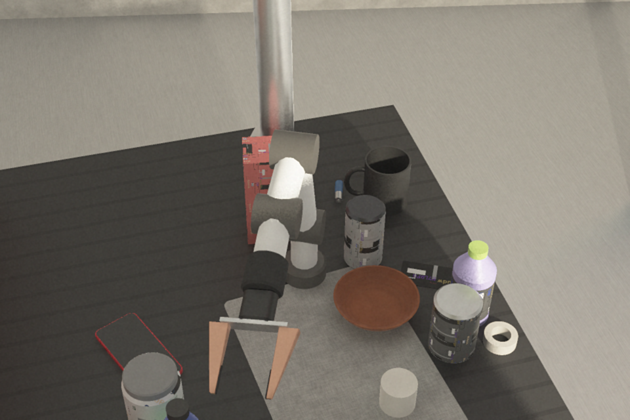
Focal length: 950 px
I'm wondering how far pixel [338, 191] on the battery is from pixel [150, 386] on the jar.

Close to 2 ft.

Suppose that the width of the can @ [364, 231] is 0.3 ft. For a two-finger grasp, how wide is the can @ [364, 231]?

0.3 ft wide.

